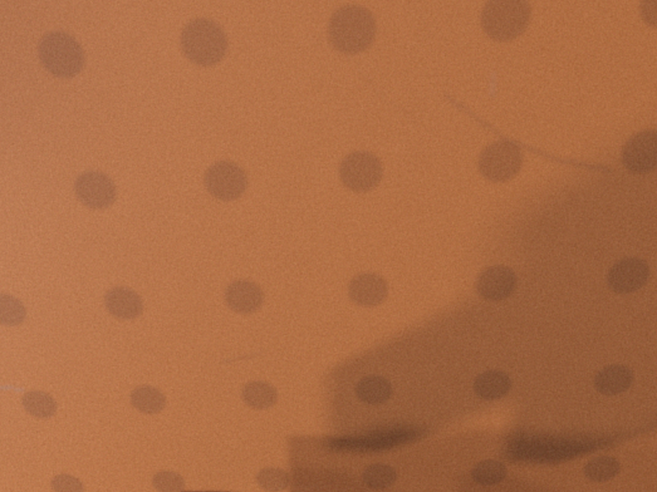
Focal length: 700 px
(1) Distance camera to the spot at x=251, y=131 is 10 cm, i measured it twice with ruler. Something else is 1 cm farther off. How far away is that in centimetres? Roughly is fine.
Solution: 11
